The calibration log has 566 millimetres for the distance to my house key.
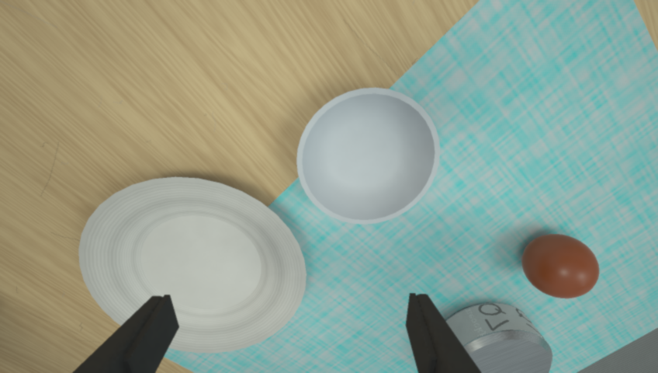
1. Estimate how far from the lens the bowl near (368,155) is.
Roughly 194 millimetres.
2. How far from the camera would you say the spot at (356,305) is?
Roughly 250 millimetres.
